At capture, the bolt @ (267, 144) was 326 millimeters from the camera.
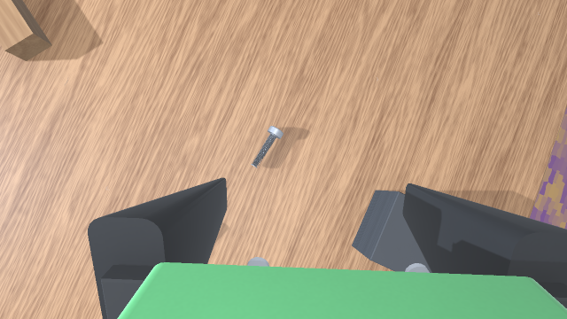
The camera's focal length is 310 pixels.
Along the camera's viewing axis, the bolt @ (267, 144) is 326 millimeters out.
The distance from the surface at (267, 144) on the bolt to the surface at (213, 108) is 72 millimeters.
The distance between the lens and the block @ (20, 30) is 311 millimeters.
